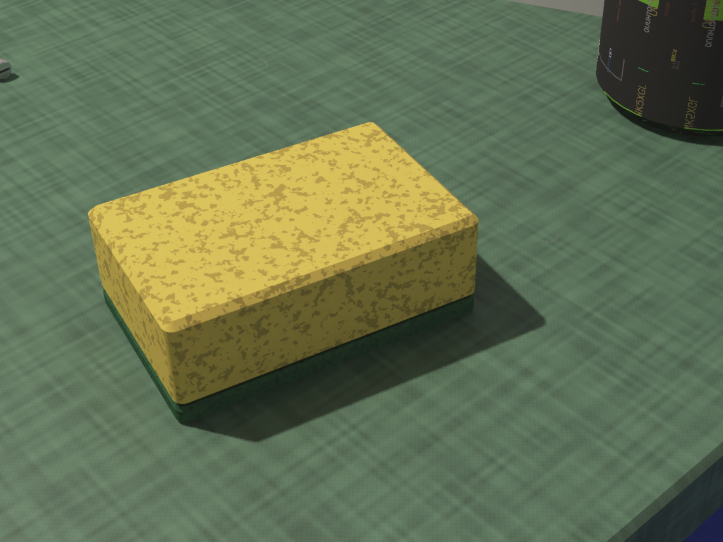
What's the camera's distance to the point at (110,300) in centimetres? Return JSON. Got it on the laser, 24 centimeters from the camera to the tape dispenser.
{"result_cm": 35.3}
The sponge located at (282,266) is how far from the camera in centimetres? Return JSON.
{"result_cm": 31.7}
